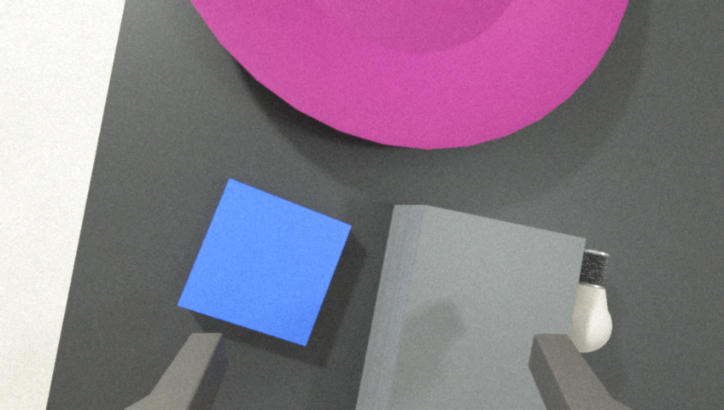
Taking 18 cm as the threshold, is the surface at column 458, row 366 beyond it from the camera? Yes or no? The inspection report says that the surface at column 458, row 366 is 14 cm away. No.
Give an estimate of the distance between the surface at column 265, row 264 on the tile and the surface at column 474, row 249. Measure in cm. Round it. 7
